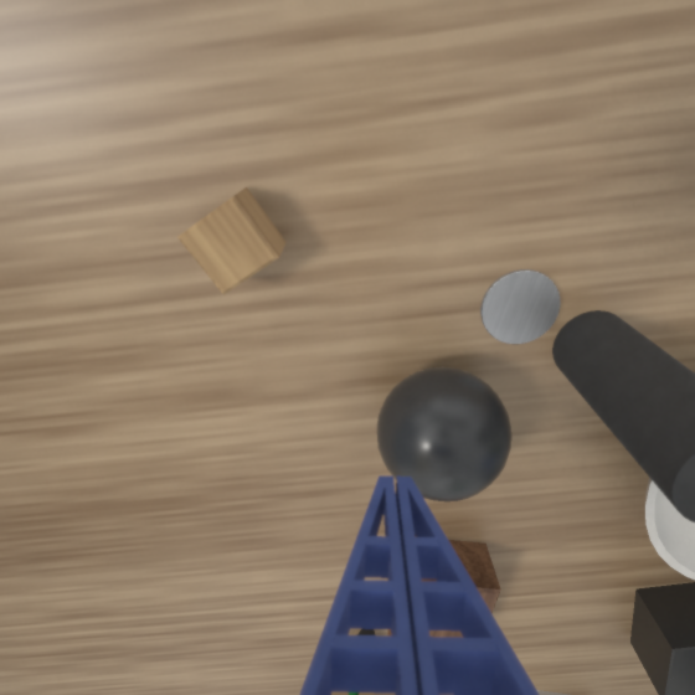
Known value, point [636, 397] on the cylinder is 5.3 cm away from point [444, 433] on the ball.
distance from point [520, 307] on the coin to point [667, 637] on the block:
16.5 cm
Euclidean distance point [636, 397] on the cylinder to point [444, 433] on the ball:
5.3 cm
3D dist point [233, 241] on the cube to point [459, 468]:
9.6 cm
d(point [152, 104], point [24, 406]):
12.7 cm
